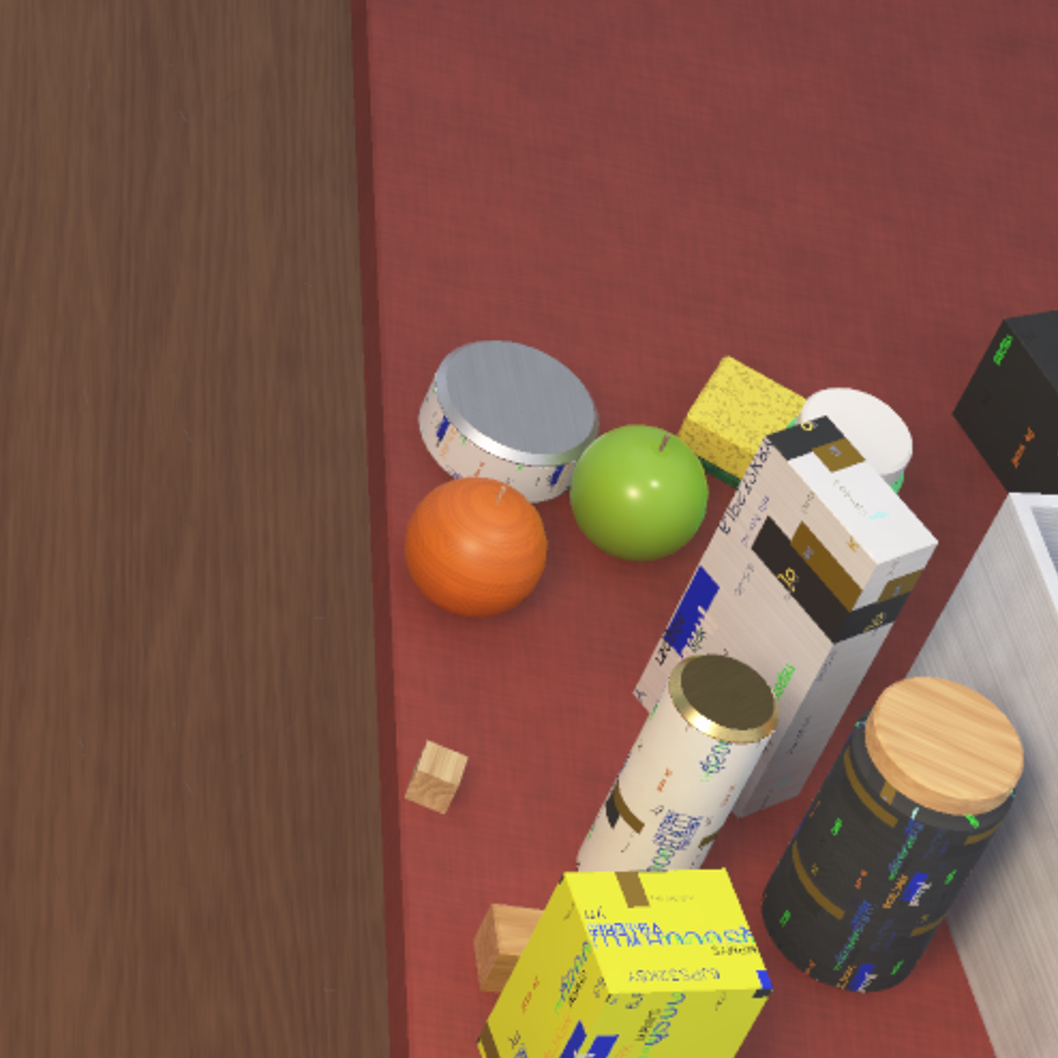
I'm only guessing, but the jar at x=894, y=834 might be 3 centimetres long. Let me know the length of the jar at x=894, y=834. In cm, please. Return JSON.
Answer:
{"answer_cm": 16}
